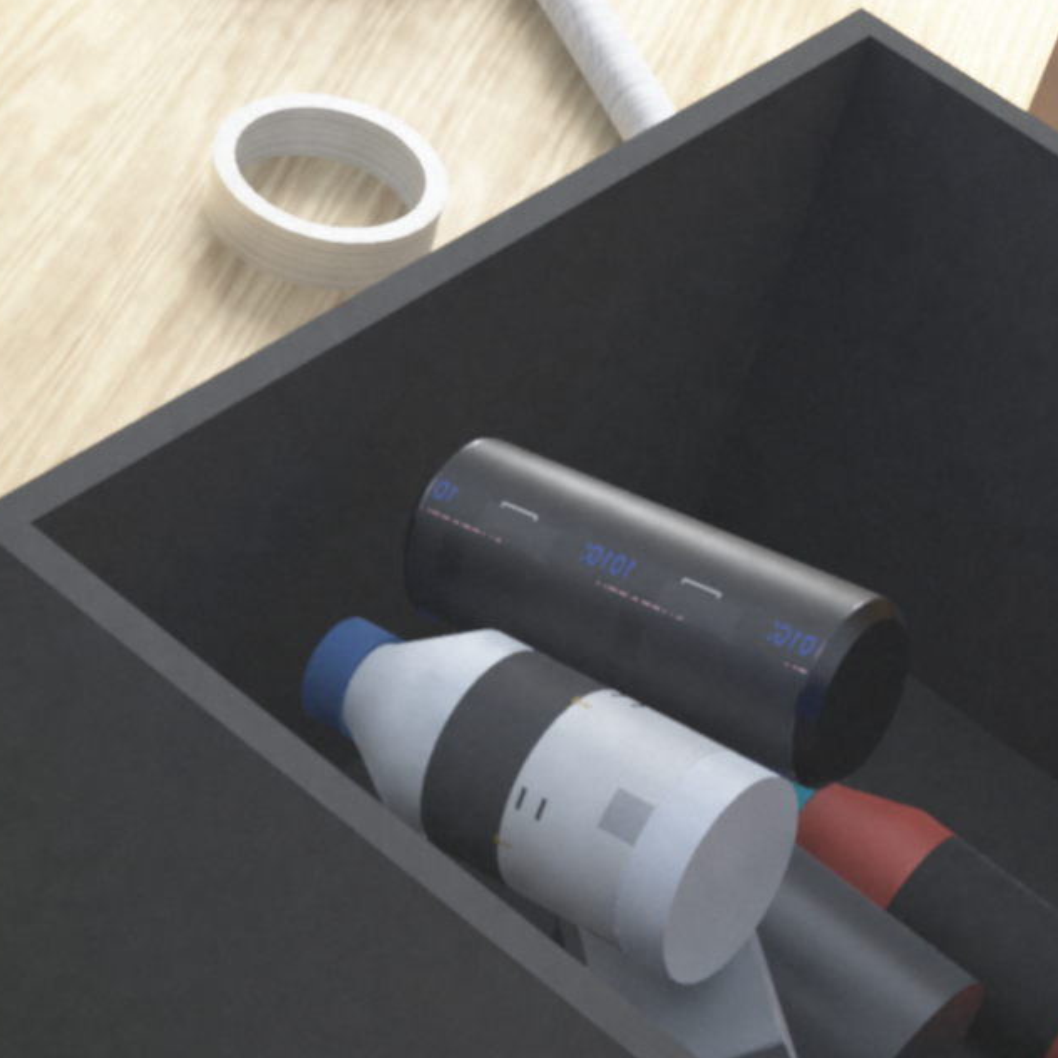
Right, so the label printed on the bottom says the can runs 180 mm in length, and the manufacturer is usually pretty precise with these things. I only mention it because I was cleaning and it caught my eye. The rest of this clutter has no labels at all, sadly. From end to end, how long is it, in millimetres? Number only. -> 180
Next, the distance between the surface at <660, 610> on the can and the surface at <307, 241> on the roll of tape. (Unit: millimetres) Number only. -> 561
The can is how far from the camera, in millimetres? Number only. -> 1123
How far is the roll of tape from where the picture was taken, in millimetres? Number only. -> 1642
